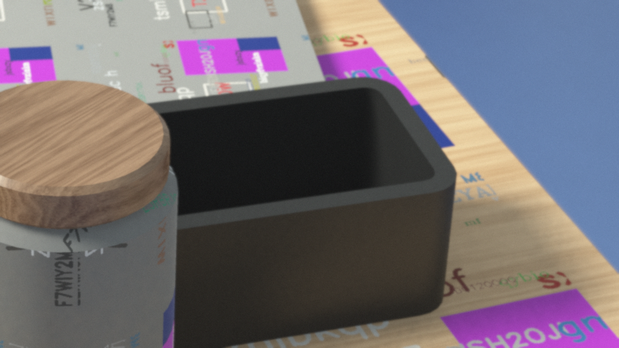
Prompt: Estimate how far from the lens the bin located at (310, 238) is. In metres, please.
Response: 0.79

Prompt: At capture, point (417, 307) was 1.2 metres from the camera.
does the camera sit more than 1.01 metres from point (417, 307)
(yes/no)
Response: Yes.

